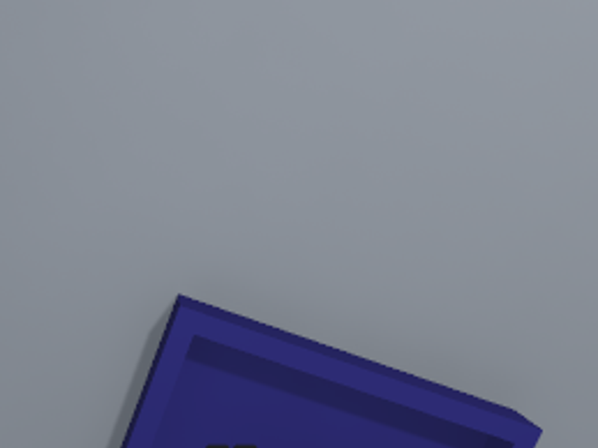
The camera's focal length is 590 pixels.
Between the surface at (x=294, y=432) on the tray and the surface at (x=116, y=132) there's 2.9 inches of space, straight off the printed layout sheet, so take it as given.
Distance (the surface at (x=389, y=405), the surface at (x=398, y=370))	0.3 inches.
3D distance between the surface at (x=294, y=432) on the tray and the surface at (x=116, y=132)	2.9 inches.
